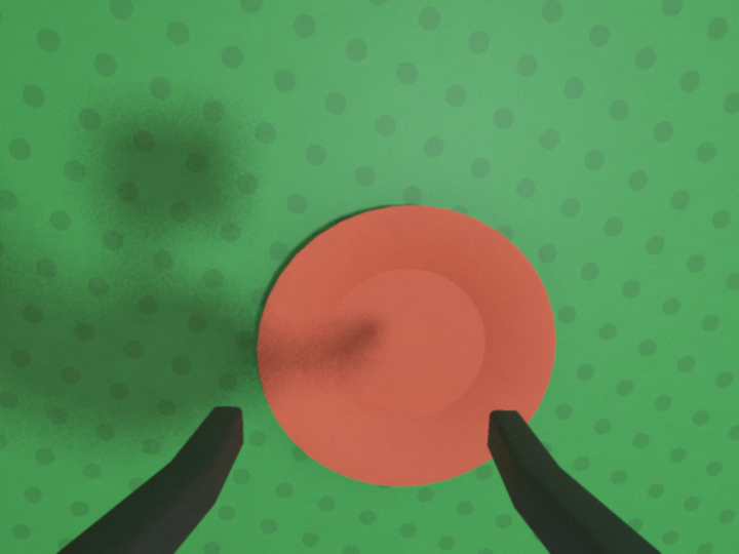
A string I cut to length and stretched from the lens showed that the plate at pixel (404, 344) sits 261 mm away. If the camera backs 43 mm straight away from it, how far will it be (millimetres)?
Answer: 304 mm
